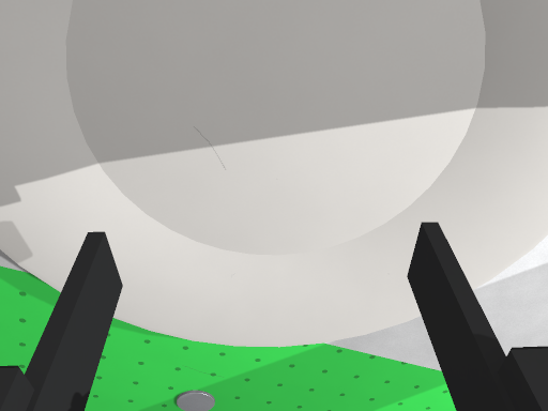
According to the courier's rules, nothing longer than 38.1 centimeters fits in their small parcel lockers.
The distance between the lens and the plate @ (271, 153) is 17.3 centimeters.
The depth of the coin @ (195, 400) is 28.4 centimeters.
